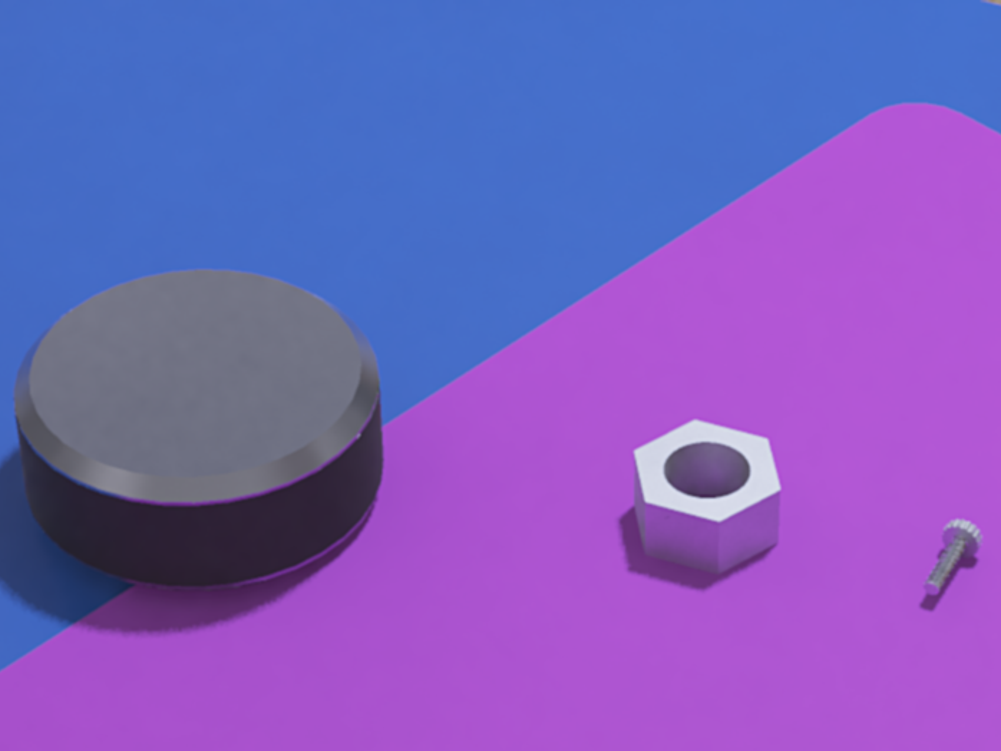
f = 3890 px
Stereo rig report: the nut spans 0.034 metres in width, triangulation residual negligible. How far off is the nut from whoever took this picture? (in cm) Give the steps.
Real size = 3.4 cm (as stated)
Edges: (634, 497), (779, 497)
Apparent size = 779 - 634 = 145 px
Depth = focal length * real size / apparent size = 3890 * 3.4 / 145 = 91.2 cm
